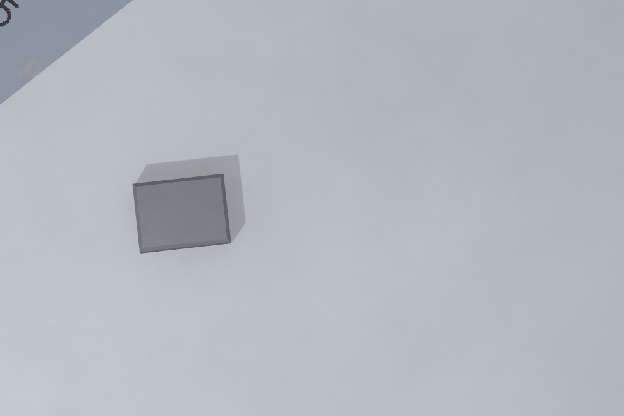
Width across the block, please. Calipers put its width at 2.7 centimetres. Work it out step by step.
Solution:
Real span = 2.7 cm (as stated)
So the width is 2.7 cm.
